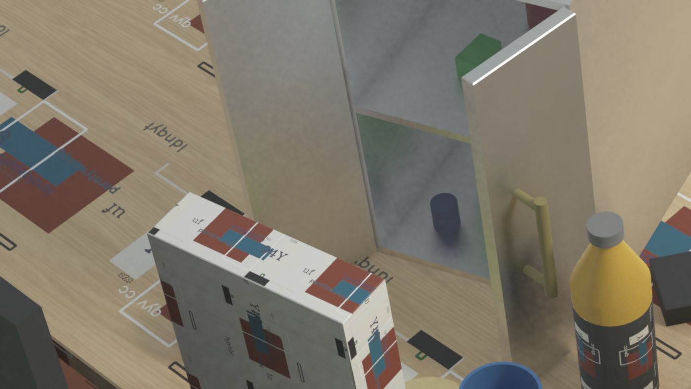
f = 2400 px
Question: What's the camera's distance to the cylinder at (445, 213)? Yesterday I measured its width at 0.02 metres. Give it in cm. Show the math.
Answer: True span ≈ 2.0 cm (as stated)
Endpoints: (432, 215), (459, 211)
Span in pixels = √((459 - 432)² + (215 - 211)²) = 27 px
Depth = focal length · true span / span in pixels = 2400 · 2.0 / 27 = 177.8 cm
